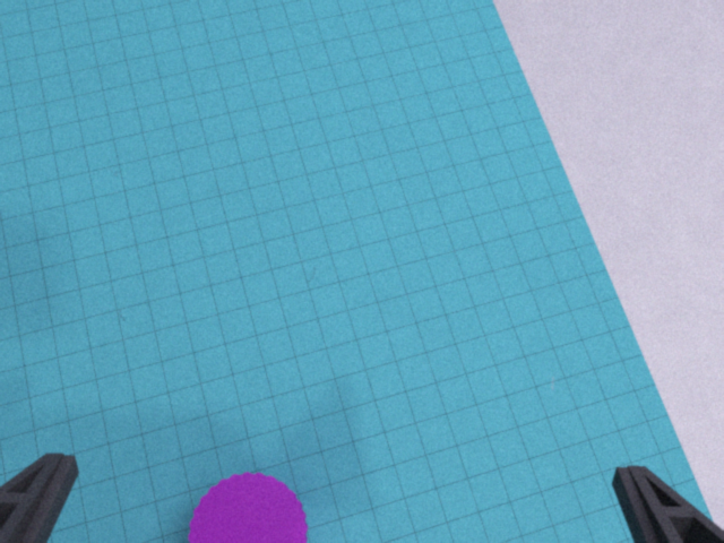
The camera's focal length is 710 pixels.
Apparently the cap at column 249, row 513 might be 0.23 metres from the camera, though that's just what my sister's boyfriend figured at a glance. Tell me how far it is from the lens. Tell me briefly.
Close to 0.217 metres.
